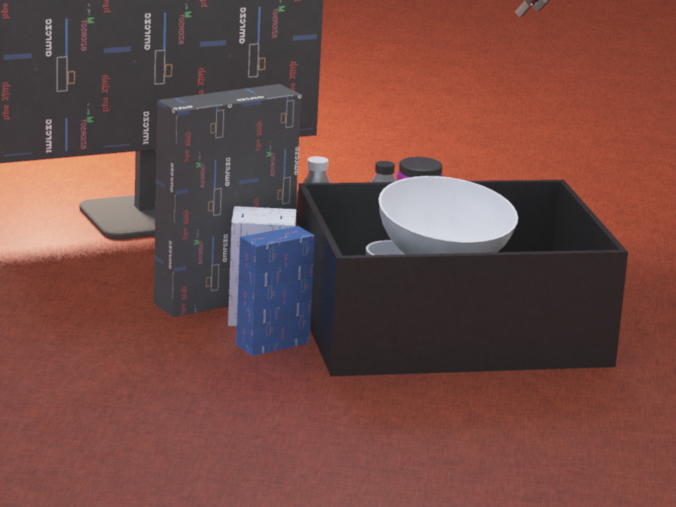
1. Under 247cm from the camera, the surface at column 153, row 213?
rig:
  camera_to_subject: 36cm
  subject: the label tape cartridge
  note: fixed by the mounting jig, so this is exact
no
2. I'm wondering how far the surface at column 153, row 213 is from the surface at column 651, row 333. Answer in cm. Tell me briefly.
My estimate is 84cm.
